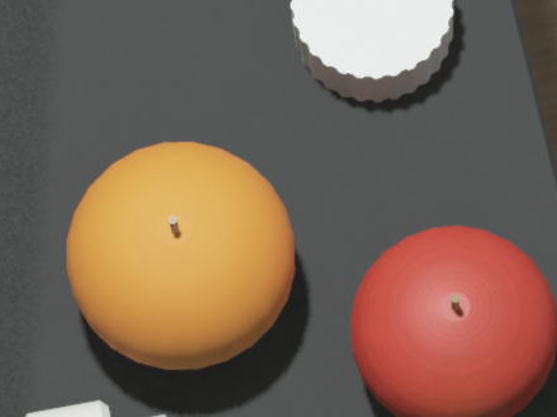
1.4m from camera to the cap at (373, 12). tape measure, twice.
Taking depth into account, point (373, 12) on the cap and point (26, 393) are 0.17m apart.
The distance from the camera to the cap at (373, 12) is 1.4m.
